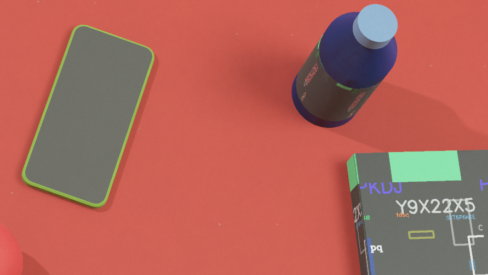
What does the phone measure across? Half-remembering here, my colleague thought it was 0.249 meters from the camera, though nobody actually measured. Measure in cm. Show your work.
Distance ≈ 125.1 cm
Opposite edges: (47, 102), (130, 131)
Size in pixels = √((130 - 47)² + (131 - 102)²) = 88 px
Focal length ≈ 1600 px
Physical size = distance × size in pixels / focal length = 125.1 × 88 / 1600 = 6.9 cm
